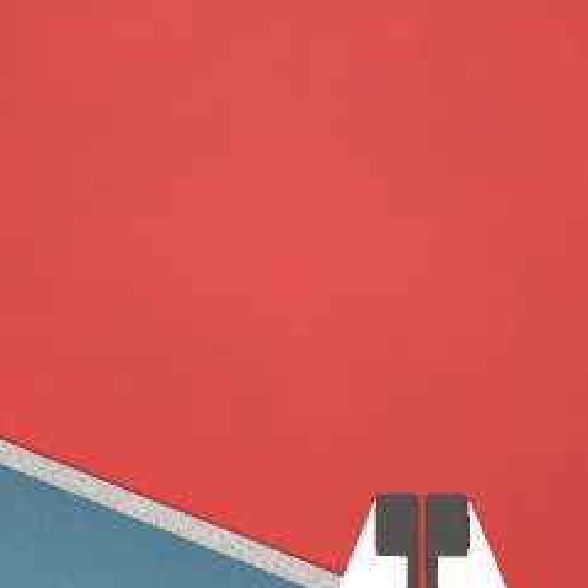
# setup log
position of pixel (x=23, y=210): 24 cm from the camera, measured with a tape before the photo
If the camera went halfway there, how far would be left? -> 12 cm
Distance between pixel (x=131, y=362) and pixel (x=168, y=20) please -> 10.5 cm
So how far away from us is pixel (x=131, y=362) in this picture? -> 23.2 cm
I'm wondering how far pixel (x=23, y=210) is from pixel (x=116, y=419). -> 7 cm
